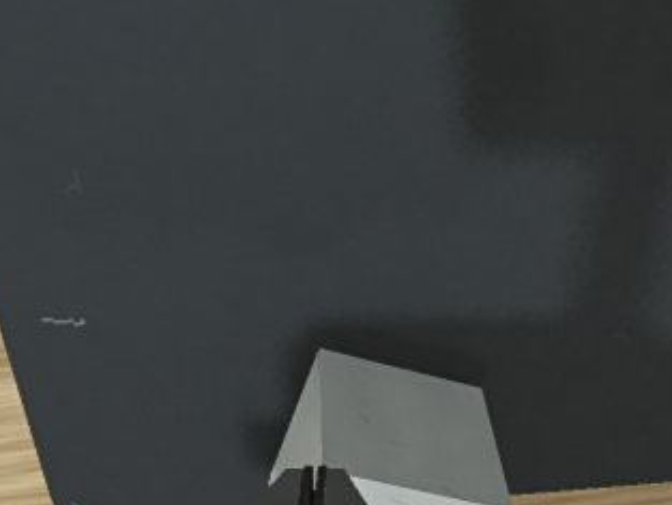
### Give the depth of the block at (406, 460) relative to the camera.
17.9 cm

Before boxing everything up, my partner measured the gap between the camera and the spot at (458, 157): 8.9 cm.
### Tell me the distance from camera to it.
8.9 cm

